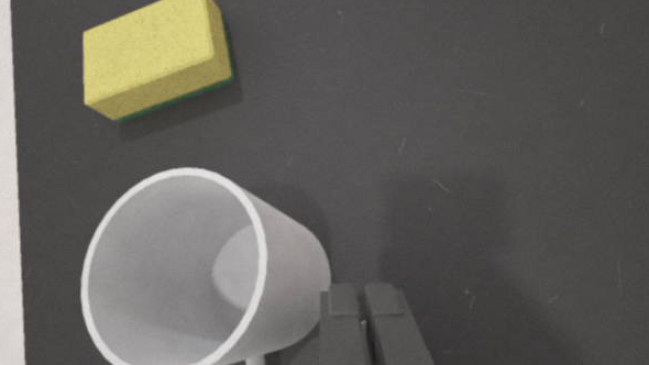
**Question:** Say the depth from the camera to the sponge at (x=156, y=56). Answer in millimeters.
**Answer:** 294

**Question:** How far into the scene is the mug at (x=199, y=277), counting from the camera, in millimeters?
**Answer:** 255

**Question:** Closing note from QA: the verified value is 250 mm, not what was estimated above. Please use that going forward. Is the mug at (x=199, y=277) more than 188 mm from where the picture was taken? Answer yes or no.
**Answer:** yes

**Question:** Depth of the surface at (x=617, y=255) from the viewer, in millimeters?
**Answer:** 213

